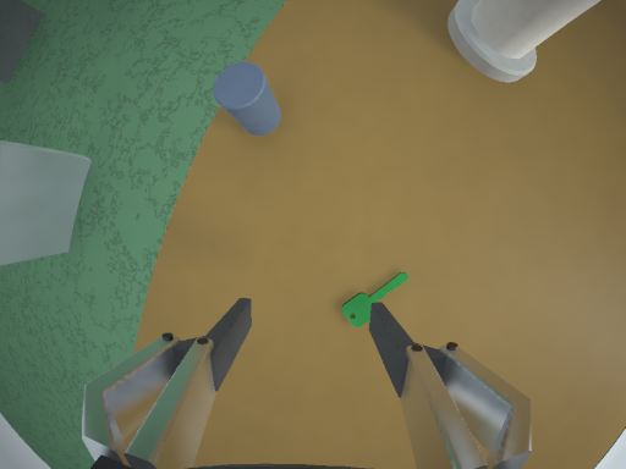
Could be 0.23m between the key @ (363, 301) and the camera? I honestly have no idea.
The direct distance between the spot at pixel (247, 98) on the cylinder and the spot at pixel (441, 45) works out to 0.175m.
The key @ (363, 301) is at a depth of 0.197m.
